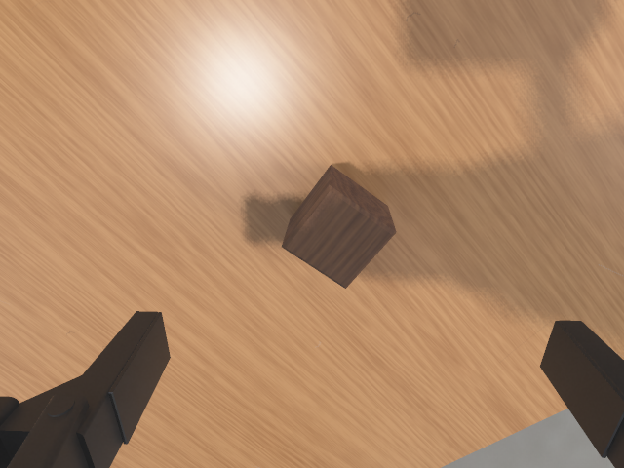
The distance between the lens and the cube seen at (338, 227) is 149 mm.
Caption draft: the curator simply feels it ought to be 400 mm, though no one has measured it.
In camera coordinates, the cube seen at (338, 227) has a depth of 149 mm.
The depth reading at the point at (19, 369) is 235 mm.
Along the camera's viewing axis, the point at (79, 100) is 167 mm out.
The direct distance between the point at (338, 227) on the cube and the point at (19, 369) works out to 221 mm.
